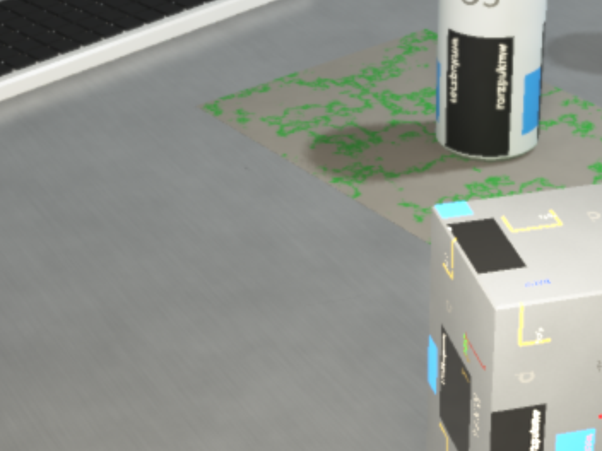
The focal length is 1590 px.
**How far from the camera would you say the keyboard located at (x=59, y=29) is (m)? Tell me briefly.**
That's 1.15 m.

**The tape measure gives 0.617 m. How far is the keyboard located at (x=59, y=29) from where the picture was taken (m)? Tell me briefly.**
0.617 m.

